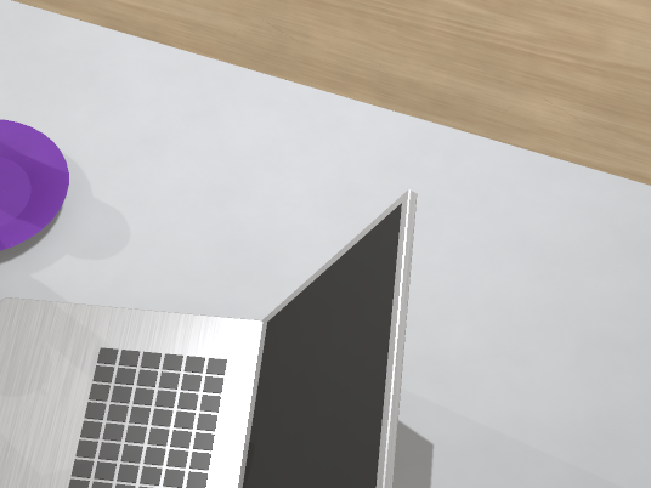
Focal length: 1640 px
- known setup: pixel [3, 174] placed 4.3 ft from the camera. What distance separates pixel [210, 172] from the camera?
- 4.3 ft
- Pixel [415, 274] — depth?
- 4.1 ft
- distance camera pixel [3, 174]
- 4.3 ft
